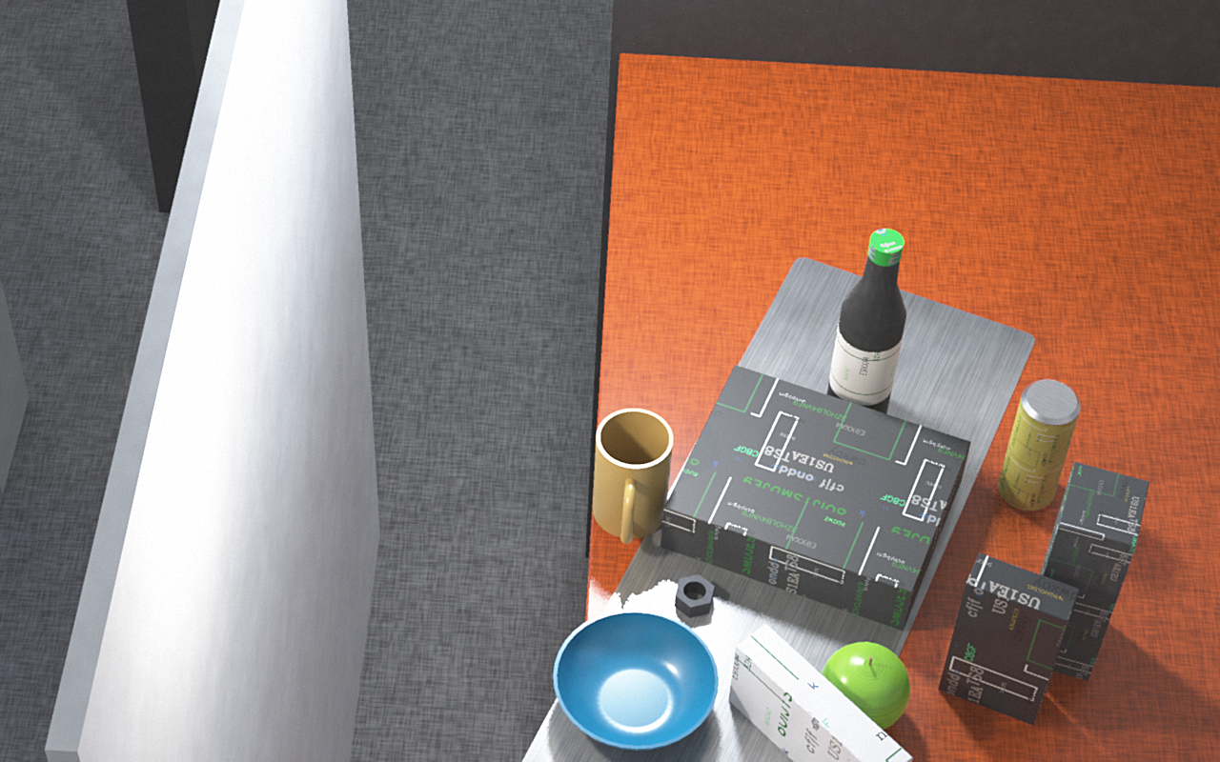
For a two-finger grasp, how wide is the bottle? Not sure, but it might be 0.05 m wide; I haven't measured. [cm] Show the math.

Depth ≈ 210.0 cm
Opposite edges: (841, 312), (904, 324)
Apparent size = √((904 − 841)² + (324 − 312)²) = 64 px
Focal length ≈ 2310 px
True size = depth × apparent size ÷ focal length = 210.0 × 64 ÷ 2310 = 5.8 cm
